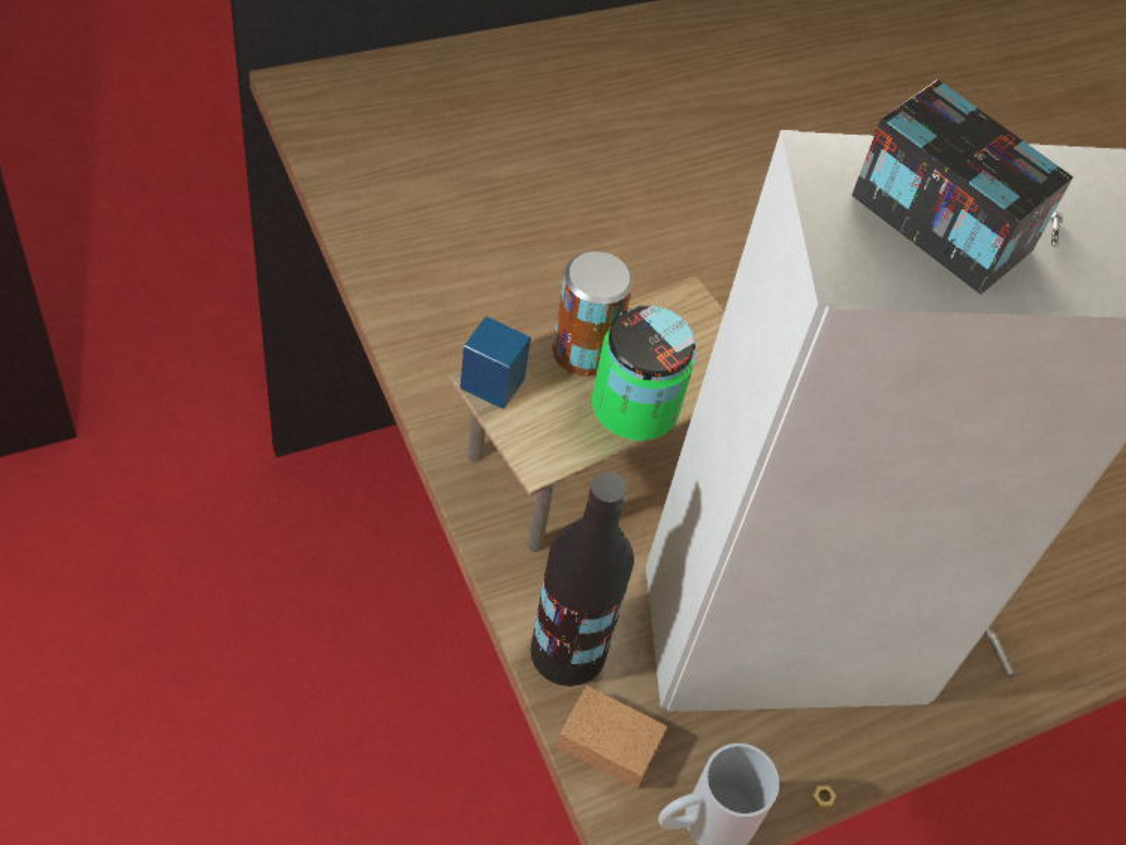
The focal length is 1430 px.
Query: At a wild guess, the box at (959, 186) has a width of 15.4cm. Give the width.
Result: 12.8cm or so.
